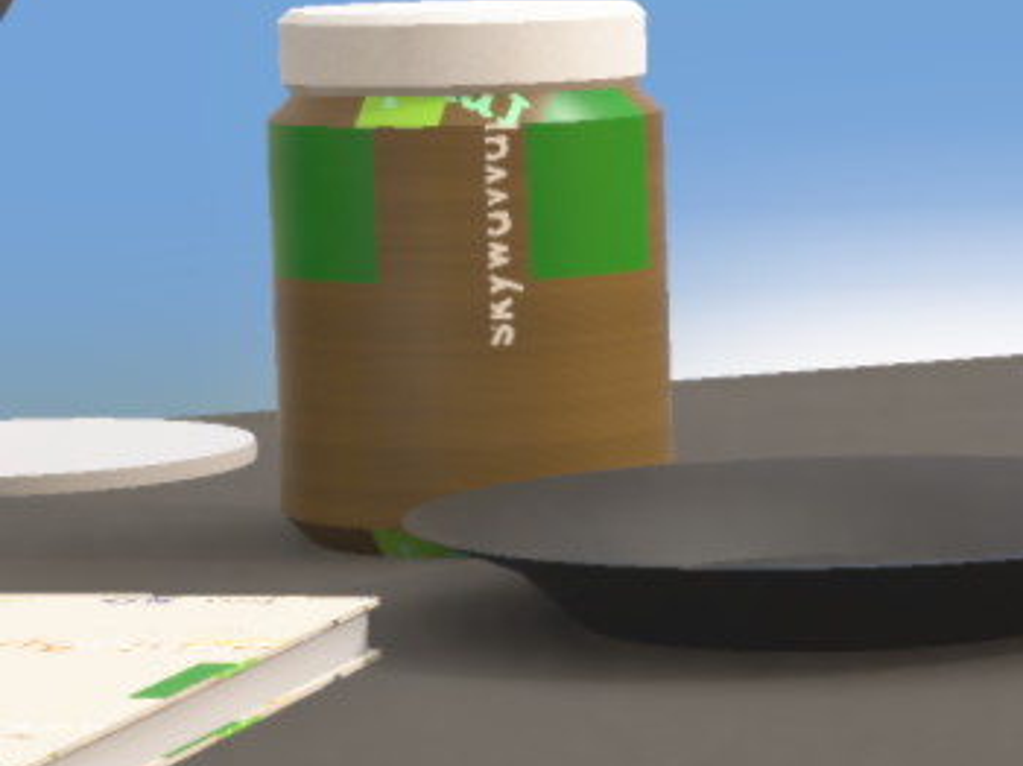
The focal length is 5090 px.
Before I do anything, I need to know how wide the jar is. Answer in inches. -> Roughly 2.8 inches
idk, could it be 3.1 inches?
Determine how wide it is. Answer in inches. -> Roughly 2.8 inches
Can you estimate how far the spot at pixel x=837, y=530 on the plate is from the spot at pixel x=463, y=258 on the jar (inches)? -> Roughly 3.3 inches
